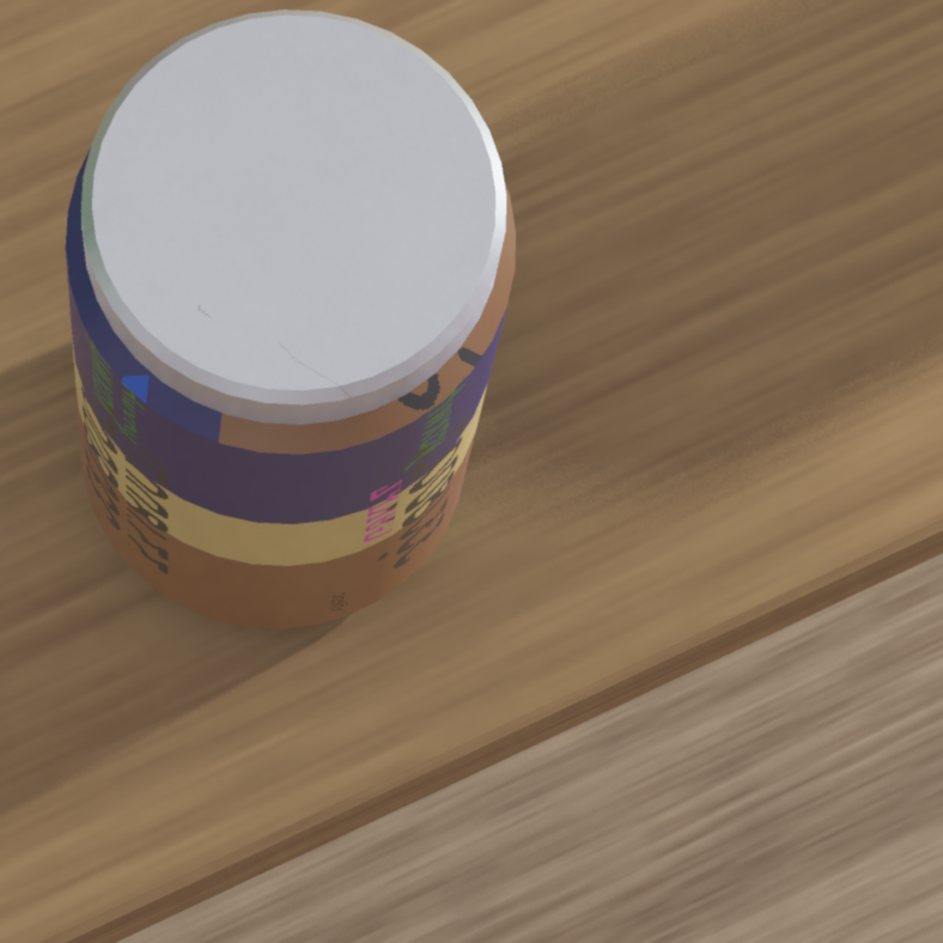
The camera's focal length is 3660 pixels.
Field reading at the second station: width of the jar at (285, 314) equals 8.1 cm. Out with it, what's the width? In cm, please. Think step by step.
Real size = 8.1 cm (your figure)
Answer: 8.1 cm
